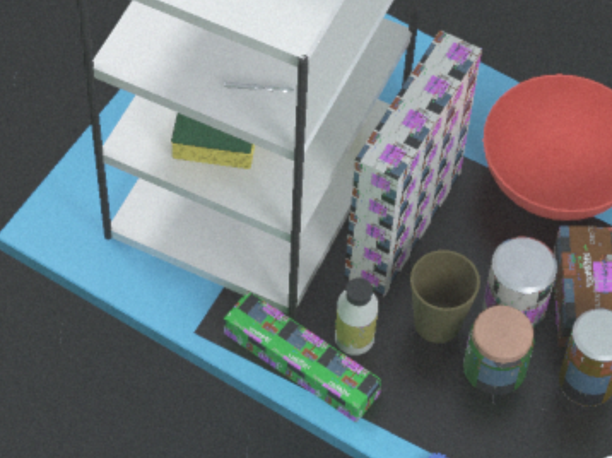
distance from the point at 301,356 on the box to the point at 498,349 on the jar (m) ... 0.2
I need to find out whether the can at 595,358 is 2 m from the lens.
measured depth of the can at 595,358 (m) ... 2.2
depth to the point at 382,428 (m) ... 2.3
